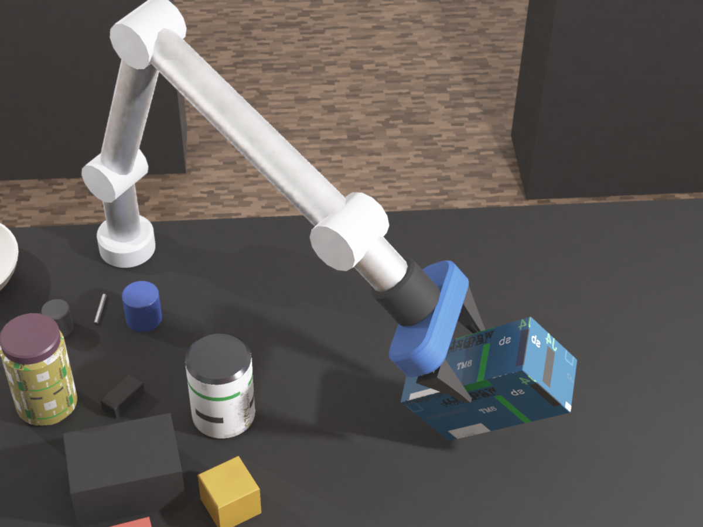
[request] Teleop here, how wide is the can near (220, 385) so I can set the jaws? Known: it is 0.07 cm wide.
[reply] 0.07 cm can't be right. It looks like about 0.07m.
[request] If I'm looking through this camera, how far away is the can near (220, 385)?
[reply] Its depth is about 1.44m.
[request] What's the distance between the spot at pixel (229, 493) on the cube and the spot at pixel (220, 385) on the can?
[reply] Just about 0.12m.
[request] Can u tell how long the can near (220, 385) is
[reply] 0.13m.
